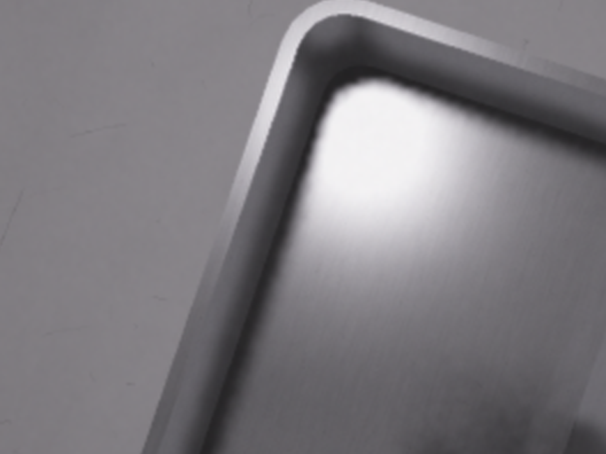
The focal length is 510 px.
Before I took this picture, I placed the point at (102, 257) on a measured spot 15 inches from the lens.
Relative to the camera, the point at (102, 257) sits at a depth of 15 inches.
